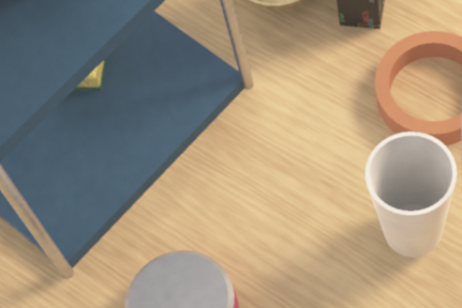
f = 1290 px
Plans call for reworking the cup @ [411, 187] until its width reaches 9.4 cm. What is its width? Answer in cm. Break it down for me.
Distance from the camera: about 95.5 cm
Edge pixels: (366, 182), (449, 203)
Size in pixels = sqrt((449 - 366)^2 + (203 - 182)^2) = 86 px
Real size = distance from the camera * size in pixels / focal length = 95.5 * 86 / 1290 = 6.4 cm
